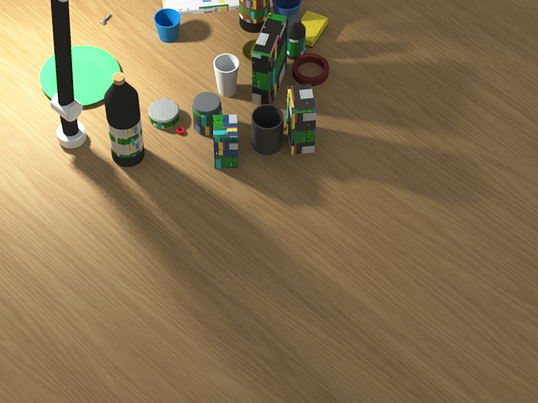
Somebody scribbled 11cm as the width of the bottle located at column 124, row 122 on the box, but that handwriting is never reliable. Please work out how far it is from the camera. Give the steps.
True size ≈ 8.6 cm
Endpoints: (107, 121), (140, 117)
Apparent size = sqrt((140 - 107)^2 + (121 - 117)^2) = 33 px
Focal length ≈ 1390 px
Depth = focal length * true size / apparent size = 1390 * 8.6 / 33 = 362.2 cm
